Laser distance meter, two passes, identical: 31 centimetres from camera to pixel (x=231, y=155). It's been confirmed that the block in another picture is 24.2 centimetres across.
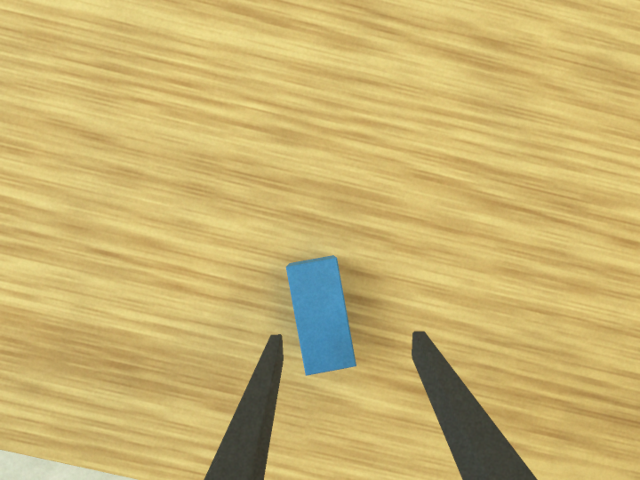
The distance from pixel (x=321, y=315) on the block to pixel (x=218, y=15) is 26.2 centimetres.
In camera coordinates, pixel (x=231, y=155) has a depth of 31 centimetres.
